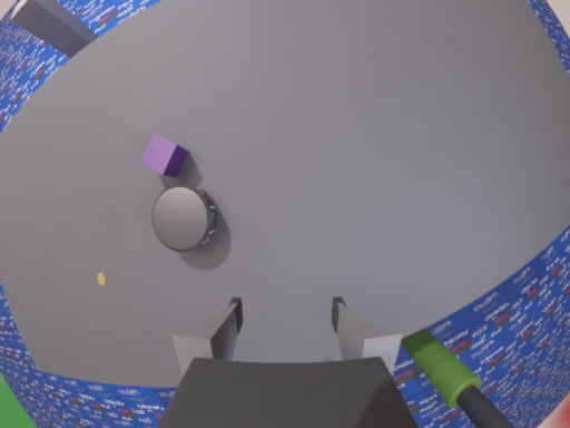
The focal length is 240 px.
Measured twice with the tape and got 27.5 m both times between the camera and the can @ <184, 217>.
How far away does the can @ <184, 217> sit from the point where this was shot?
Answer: About 27.5 centimetres, going by the photo. Is 27.5 m a typo?
